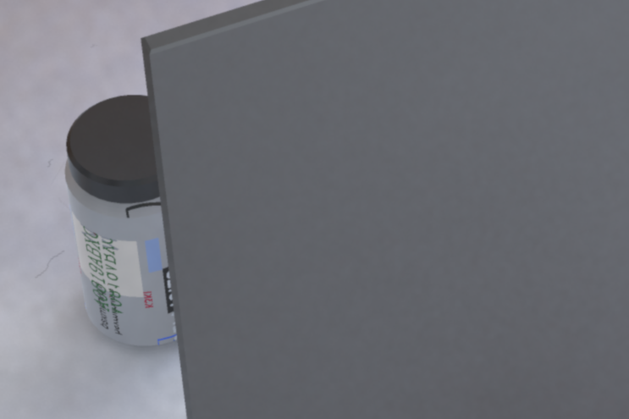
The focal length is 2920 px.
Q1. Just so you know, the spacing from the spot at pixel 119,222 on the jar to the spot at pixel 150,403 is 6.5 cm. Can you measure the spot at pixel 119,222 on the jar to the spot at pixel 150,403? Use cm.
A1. 6.5 cm

